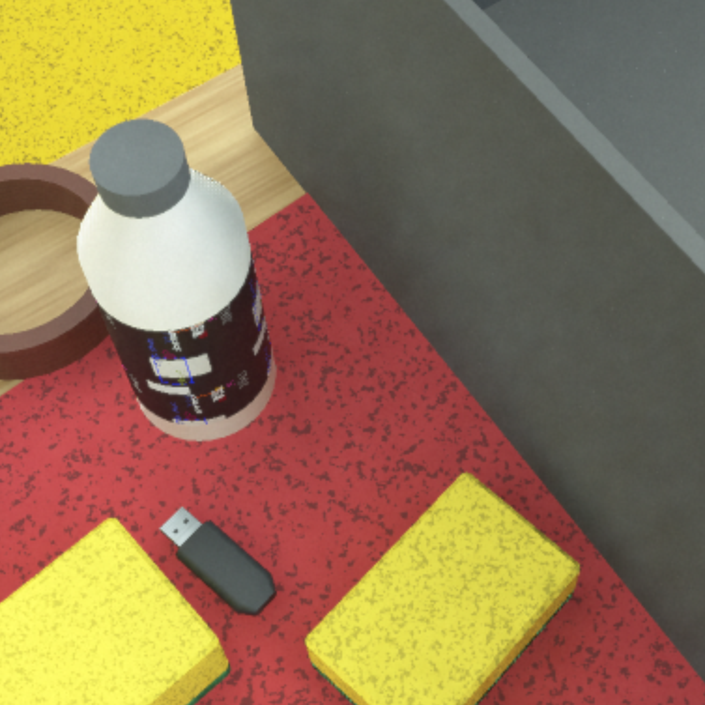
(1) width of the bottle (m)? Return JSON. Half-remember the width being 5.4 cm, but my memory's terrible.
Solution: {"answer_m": 0.055}
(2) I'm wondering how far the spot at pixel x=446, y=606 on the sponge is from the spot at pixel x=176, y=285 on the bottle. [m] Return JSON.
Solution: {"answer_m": 0.149}
